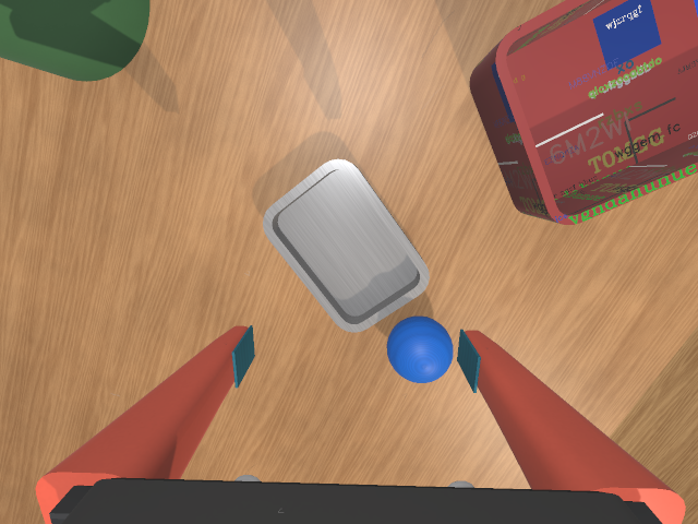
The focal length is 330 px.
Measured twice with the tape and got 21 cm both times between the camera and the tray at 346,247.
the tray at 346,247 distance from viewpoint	21 cm
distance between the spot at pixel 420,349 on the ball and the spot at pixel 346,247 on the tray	7.5 cm
